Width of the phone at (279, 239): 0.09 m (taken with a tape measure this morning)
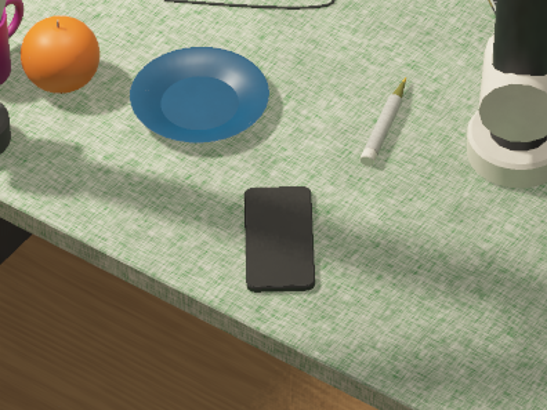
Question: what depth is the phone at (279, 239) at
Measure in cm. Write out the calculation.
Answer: Real size = 9.0 cm (your figure)
Edge pixels: (245, 240), (312, 238)
Size in pixels = √((312 − 245)² + (240 − 238)²) = 67 px
Focal length ≈ 3450 px
Depth = focal length × real size ÷ size in pixels = 3450 × 9.0 ÷ 67 = 463.4 cm
